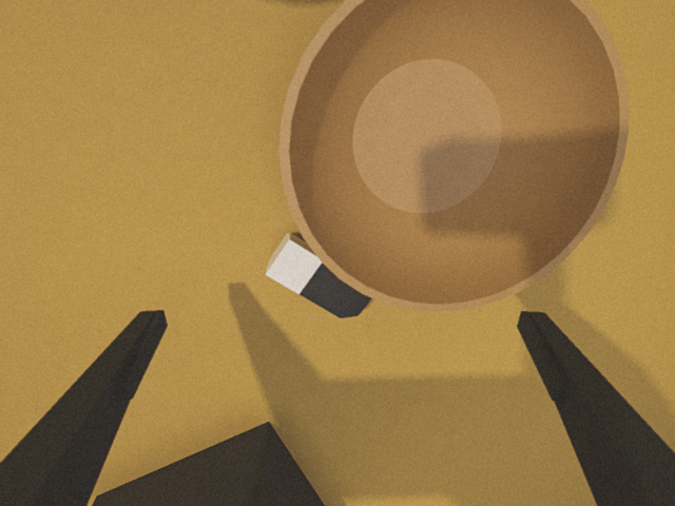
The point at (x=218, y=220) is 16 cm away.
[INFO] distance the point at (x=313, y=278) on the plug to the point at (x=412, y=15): 8 cm
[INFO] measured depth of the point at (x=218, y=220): 16 cm
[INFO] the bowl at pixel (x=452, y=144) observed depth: 15 cm
